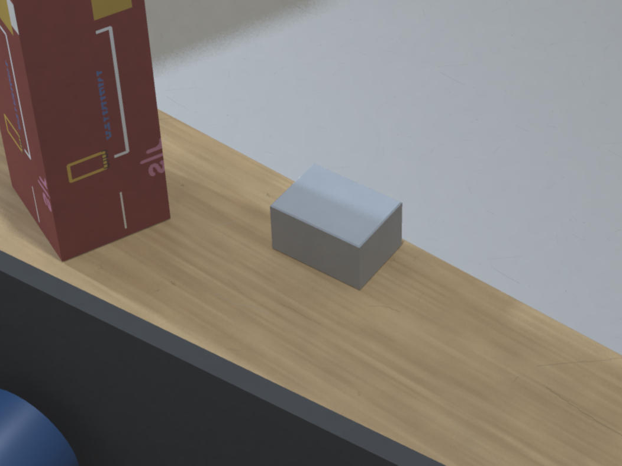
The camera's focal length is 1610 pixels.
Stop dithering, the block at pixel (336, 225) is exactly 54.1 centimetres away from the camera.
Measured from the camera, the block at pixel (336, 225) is 54.1 centimetres away.
